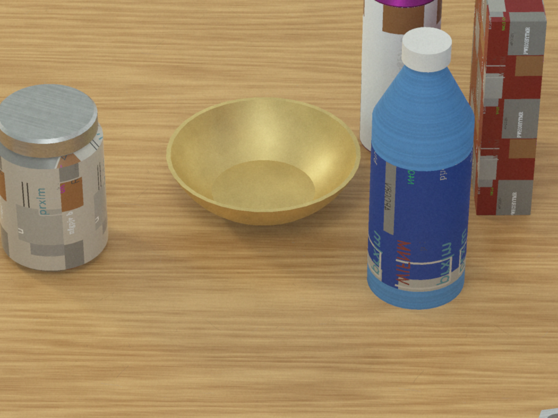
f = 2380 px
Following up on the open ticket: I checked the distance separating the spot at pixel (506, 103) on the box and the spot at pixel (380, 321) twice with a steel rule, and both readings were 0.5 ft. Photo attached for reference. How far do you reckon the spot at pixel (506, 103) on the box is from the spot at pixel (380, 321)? 0.5 ft
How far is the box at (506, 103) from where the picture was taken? 4.7 ft
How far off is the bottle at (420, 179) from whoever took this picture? 4.4 ft
